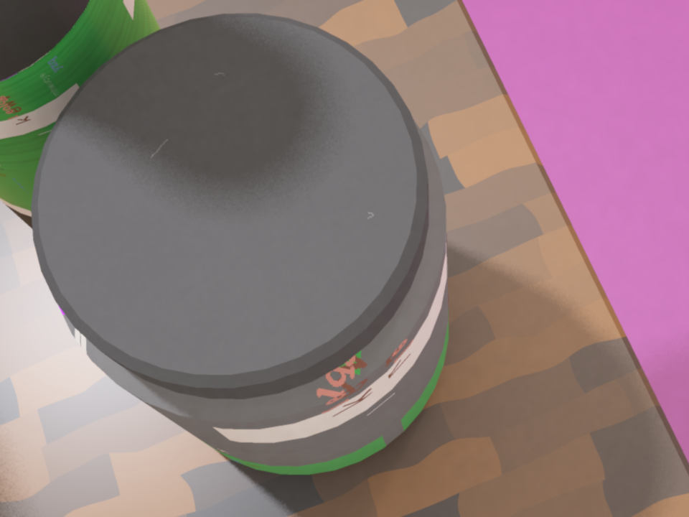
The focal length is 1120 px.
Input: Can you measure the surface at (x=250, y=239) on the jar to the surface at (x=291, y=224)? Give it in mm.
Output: 8
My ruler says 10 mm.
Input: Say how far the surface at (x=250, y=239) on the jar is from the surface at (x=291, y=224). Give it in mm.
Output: 10
